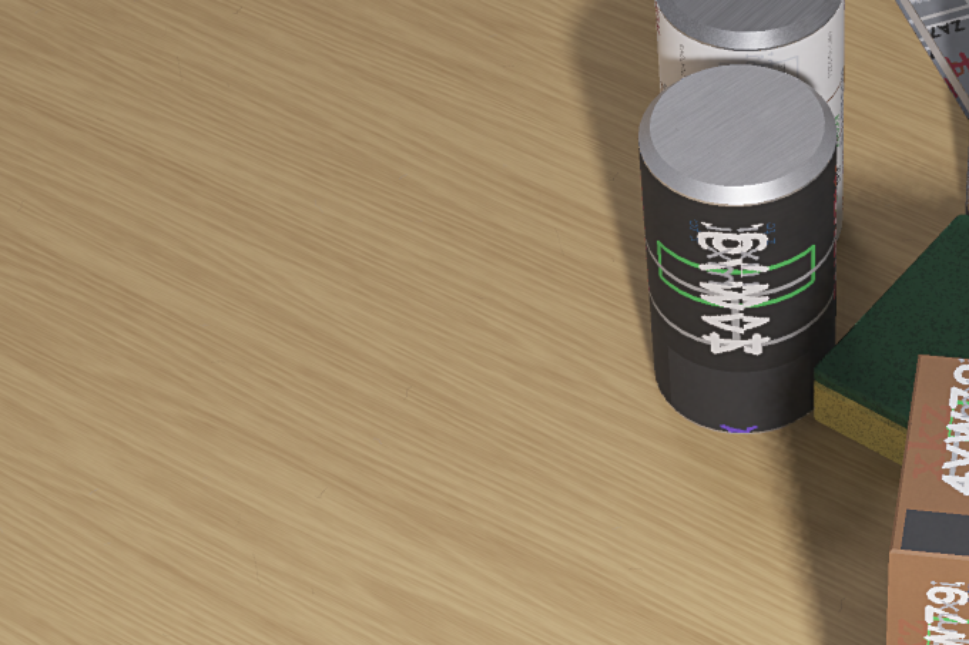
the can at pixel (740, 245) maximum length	132 mm
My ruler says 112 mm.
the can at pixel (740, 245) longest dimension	112 mm
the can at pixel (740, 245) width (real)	55 mm
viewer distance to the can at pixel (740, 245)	803 mm
